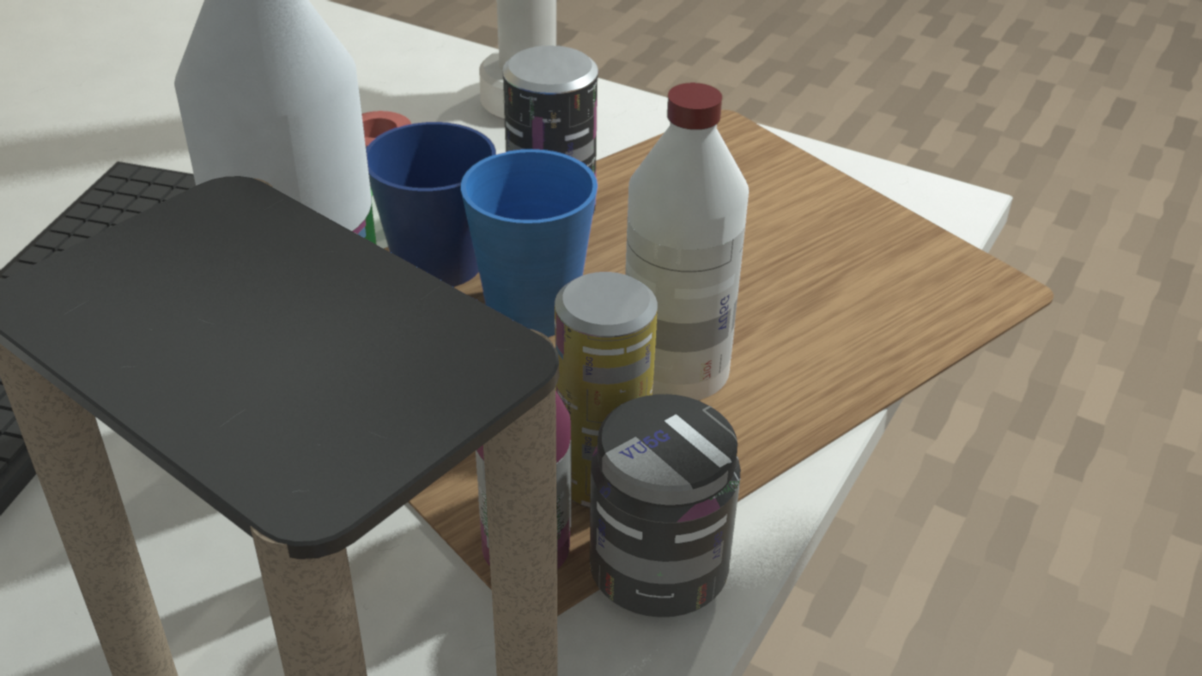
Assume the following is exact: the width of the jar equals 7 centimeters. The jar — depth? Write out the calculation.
Physical size = 7.0 cm (your figure)
Edges: (591, 504), (736, 507)
Size in the image = √((736 − 591)² + (507 − 504)²) = 145 px
Focal length ≈ 1270 px
Distance = focal length × physical size ÷ size in the image = 1270 × 7.0 ÷ 145 = 61.3 cm
